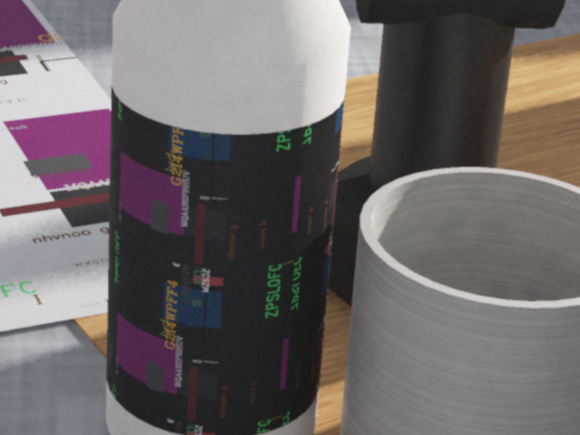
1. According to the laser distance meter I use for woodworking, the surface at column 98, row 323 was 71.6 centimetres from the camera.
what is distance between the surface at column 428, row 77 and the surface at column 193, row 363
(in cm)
17.7
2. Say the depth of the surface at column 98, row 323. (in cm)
71.6
